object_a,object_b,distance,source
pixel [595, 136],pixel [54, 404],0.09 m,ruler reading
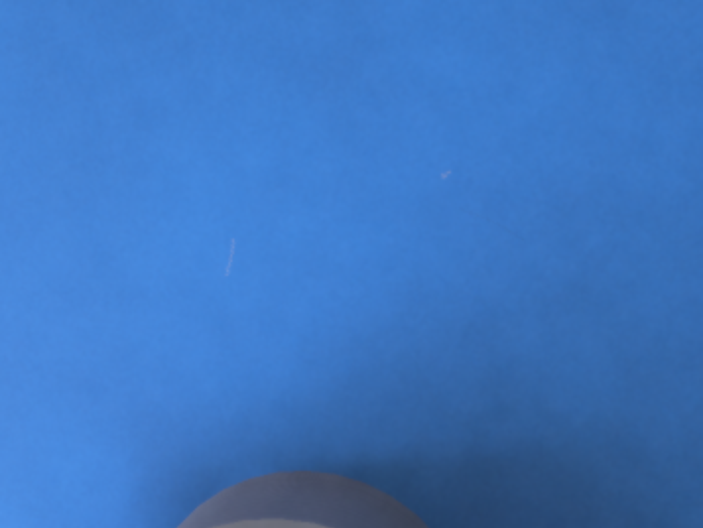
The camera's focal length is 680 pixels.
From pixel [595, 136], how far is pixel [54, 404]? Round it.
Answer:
0.09 m
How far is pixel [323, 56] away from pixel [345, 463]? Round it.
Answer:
0.06 m
